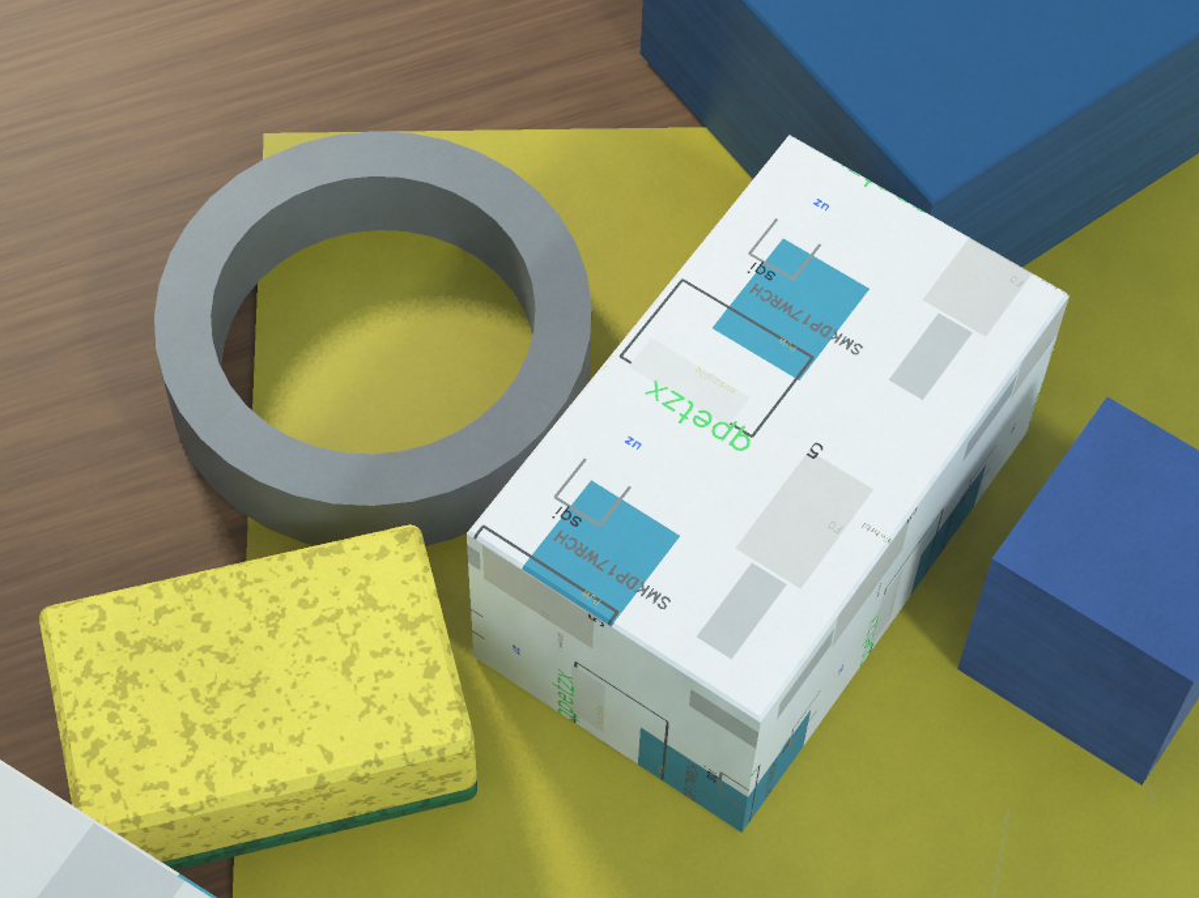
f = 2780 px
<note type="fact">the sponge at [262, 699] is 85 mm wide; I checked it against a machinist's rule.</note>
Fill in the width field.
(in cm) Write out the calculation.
Physical span ≈ 8.5 cm, as given
Answer: 8.5 cm
